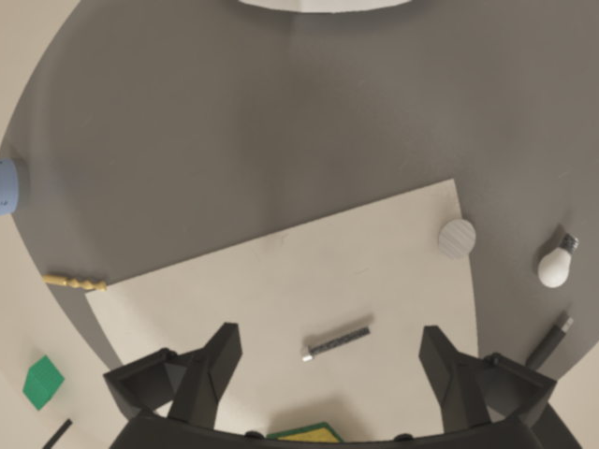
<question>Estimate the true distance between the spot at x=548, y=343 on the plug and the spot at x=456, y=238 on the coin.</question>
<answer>12.7 cm.</answer>
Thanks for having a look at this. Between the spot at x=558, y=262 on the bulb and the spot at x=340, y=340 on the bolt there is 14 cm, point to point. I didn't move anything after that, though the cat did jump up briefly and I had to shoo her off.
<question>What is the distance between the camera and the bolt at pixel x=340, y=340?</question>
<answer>15 cm.</answer>
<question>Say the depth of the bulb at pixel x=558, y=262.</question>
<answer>11.5 cm.</answer>
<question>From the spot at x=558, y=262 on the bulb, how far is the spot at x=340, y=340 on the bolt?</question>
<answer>14 cm.</answer>
